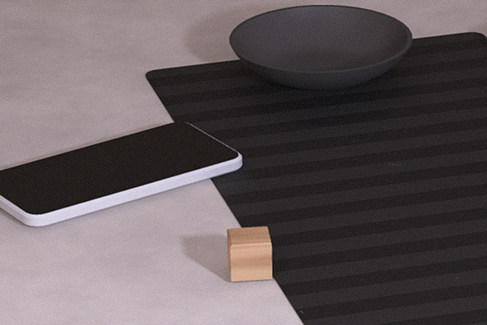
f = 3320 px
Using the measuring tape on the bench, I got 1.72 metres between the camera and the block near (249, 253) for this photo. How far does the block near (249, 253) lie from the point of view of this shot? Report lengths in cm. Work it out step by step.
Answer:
Distance from the camera = 172.0 cm (given)
So the depth is 172.0 cm.
